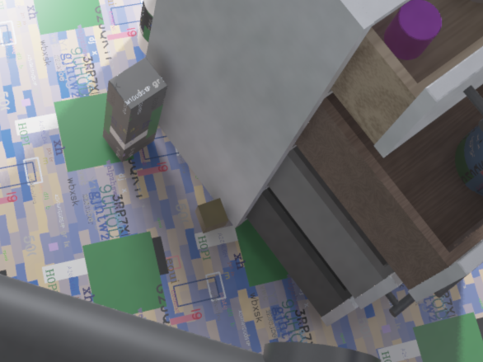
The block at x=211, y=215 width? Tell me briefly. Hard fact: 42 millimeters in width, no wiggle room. It's 42 millimeters, as stated.
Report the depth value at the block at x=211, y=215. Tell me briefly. That's 1629 millimeters.
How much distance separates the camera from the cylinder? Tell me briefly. The camera is 1106 millimeters from the cylinder.
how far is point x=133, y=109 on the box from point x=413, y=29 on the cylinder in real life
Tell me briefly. It comes to 489 millimeters.
